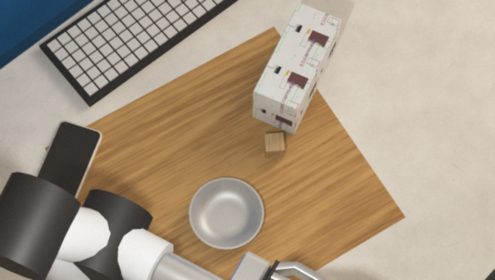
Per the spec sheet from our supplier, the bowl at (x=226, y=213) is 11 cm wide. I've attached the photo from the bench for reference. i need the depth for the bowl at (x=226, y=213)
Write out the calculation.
Real span ≈ 11.0 cm (your figure)
Opposite edges: (189, 213), (263, 213)
Span in the image = 263 − 189 = 74 px
Focal length ≈ 960 px
Depth = focal length × real span / span in the image = 960 × 11.0 / 74 = 142.7 cm
